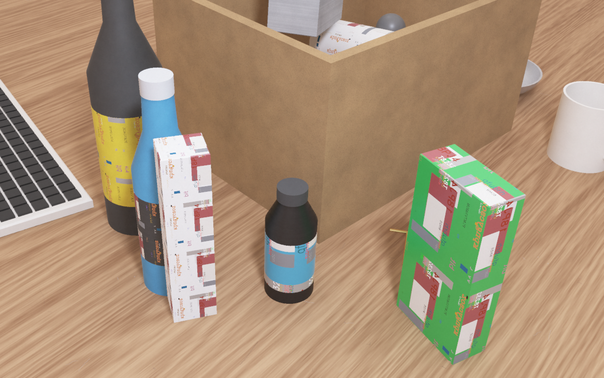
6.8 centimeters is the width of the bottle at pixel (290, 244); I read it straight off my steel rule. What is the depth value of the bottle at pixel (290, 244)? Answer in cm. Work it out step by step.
Actual size = 6.8 cm (as stated)
Endpoints: (265, 240), (316, 241)
Size in the image = √((316 − 265)² + (241 − 240)²) = 51 px
Focal length ≈ 700 px
Distance from the camera = focal length × actual size / size in the image = 700 × 6.8 / 51 = 93.3 cm
